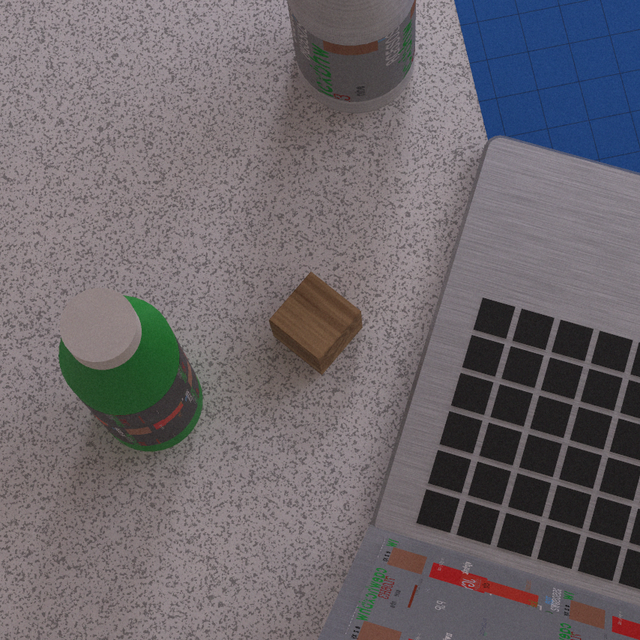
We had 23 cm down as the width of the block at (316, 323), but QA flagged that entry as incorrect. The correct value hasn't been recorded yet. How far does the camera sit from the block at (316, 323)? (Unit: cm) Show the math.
Real size ≈ 3.6 cm
Edges: (286, 299), (345, 346)
Size in the image = √((345 − 286)² + (346 − 299)²) = 75 px
Focal length ≈ 1630 px
Depth = focal length × real size / size in the image = 1630 × 3.6 / 75 = 78.2 cm
